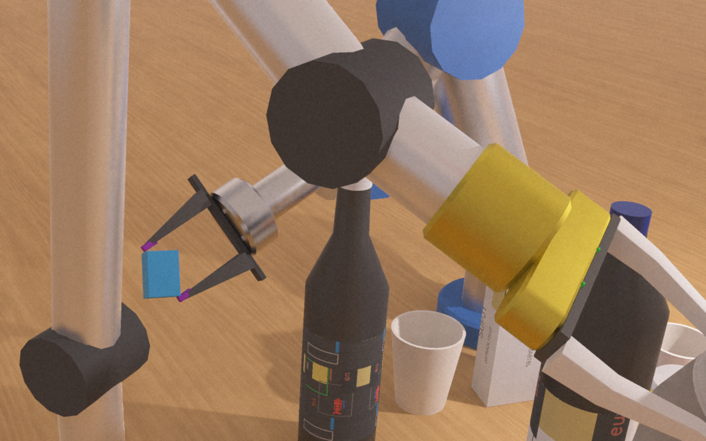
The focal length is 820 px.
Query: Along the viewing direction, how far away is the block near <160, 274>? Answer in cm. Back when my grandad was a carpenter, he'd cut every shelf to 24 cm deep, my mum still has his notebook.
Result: 82
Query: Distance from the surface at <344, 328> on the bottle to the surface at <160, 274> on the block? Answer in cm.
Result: 21
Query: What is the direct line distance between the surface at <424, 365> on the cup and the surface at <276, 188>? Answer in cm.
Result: 24
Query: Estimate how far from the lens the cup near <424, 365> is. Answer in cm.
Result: 84
